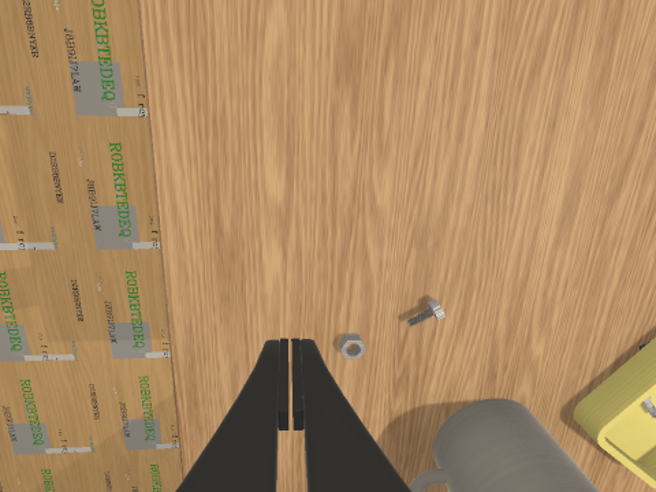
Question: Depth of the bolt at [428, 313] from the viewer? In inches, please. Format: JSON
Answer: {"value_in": 11.5}

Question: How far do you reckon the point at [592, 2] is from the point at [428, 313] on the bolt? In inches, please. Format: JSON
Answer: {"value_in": 8.2}

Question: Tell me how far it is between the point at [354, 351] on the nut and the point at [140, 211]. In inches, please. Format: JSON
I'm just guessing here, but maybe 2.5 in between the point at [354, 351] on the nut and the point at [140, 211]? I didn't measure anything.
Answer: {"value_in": 40.5}

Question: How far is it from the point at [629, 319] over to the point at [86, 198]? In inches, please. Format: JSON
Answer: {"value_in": 47.8}

